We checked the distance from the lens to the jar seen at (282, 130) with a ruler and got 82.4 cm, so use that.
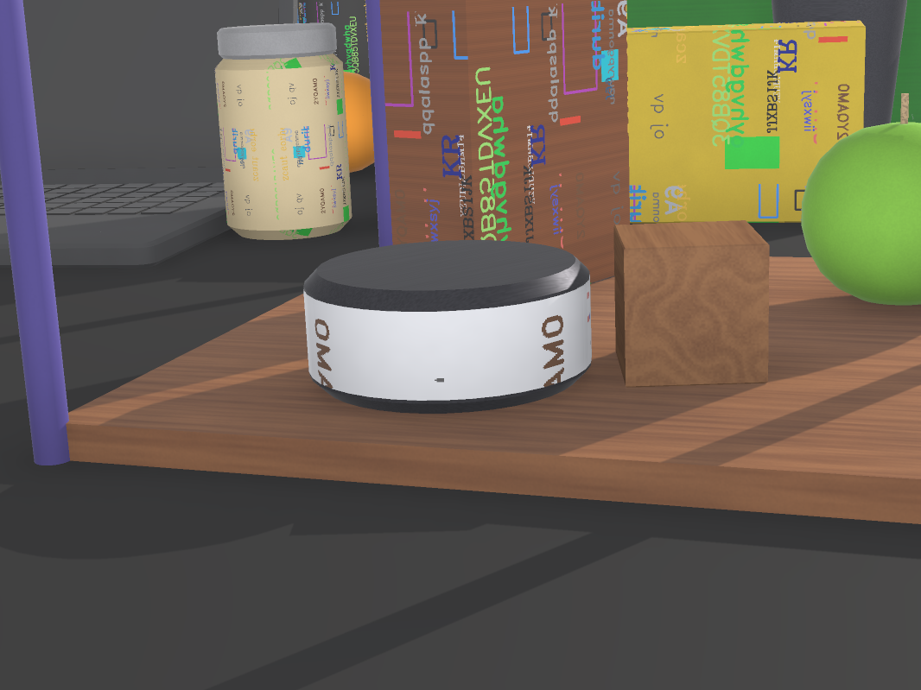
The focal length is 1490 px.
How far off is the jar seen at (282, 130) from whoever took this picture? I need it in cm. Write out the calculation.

Depth = 82.4 cm (as stated)
Answer: 82.4 cm
